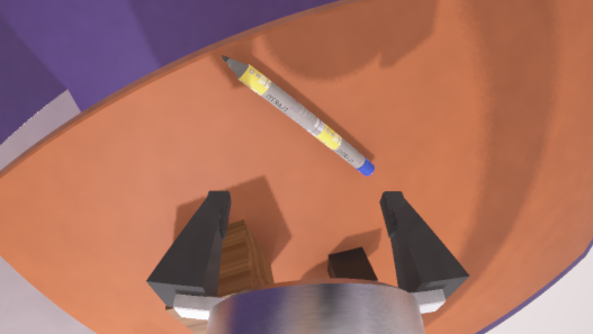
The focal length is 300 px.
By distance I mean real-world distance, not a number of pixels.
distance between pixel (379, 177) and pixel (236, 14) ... 66 centimetres
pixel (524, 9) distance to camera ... 16 centimetres
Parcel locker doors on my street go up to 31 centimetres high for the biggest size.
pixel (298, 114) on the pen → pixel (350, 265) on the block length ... 15 centimetres
